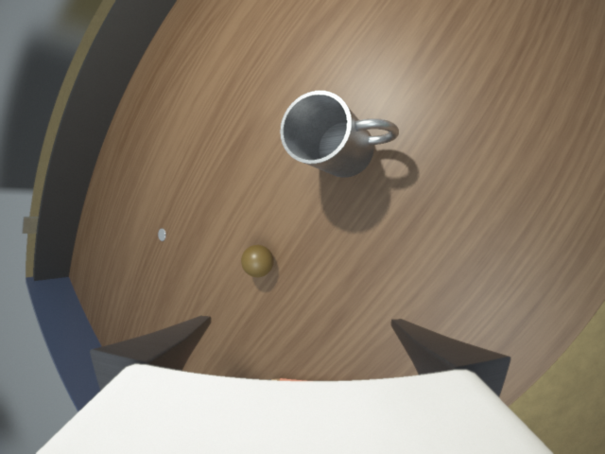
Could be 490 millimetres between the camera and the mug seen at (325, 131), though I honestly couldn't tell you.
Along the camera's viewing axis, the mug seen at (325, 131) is 349 millimetres out.
